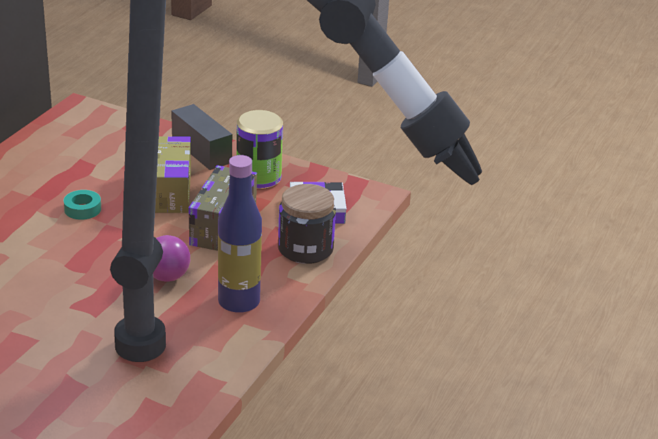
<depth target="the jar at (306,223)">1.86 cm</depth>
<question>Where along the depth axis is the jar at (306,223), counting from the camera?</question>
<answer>I think there's been a mix-up: it looks like 1.86 m, not 1.86 cm.</answer>
